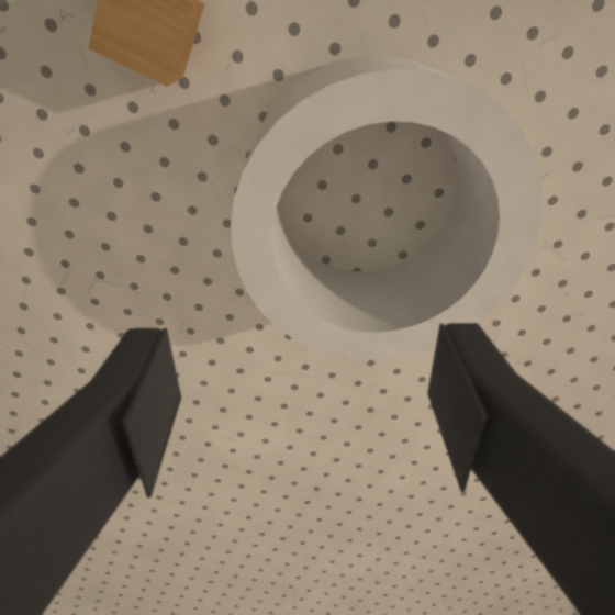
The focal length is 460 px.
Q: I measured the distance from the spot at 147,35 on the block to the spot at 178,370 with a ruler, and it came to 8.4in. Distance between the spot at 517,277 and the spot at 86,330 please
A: ~10.5in
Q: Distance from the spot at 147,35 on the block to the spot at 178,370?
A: 8.4in
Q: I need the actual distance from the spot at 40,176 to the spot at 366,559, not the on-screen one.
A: ~17.7in
